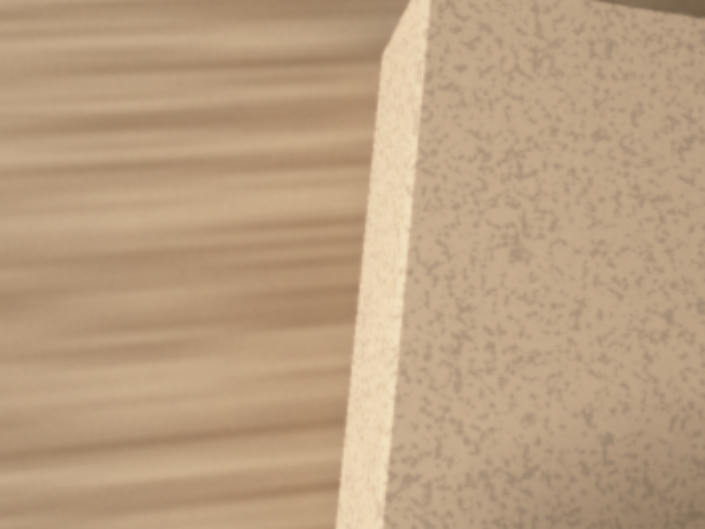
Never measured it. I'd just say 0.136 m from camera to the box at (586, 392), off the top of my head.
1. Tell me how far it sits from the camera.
About 0.143 m
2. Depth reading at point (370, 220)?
About 0.172 m
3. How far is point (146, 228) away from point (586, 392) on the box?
About 0.072 m
